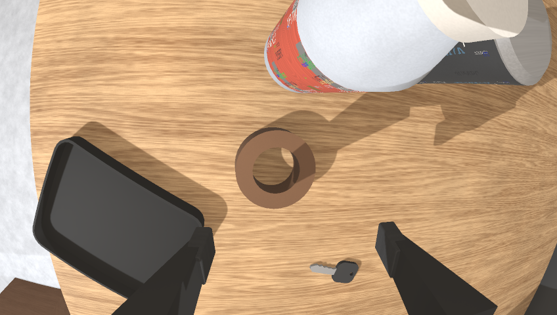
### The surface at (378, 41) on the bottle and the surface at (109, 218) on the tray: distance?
8.4 inches

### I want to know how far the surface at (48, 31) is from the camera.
6 inches

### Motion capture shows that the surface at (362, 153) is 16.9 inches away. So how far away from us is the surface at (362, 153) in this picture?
16.9 inches

